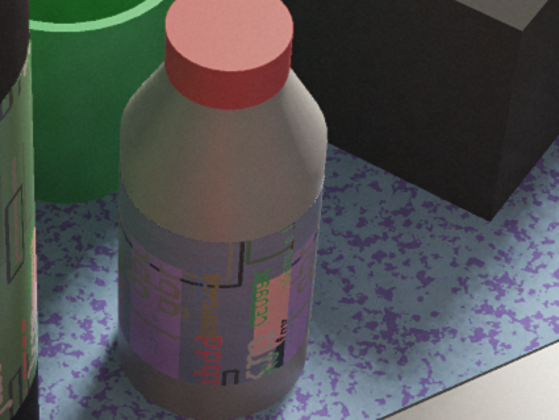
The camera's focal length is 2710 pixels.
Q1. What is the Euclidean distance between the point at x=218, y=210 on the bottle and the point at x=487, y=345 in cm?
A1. About 11.5 cm

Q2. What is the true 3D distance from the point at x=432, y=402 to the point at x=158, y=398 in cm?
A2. About 7.2 cm

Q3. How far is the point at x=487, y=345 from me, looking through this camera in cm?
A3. About 73.2 cm

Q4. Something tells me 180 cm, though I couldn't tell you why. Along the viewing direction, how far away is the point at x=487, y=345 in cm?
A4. About 73.2 cm

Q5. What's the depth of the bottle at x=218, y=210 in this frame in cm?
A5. About 64.8 cm

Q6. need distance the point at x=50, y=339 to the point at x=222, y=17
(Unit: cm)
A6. About 12.7 cm

